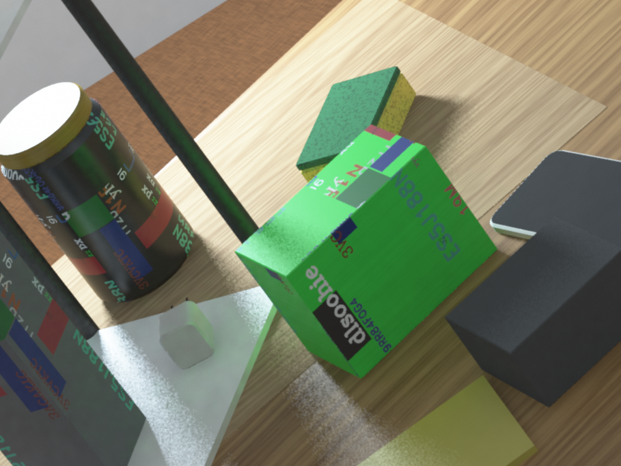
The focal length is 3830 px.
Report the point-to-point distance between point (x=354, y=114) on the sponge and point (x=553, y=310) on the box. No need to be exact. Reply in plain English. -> Looks like 0.4 meters.
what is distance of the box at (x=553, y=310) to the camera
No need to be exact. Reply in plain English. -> Somewhere near 2.4 meters.
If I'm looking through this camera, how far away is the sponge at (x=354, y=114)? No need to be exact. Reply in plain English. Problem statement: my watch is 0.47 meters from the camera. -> Roughly 2.8 meters.
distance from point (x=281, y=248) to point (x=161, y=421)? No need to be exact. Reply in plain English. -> Looks like 0.2 meters.
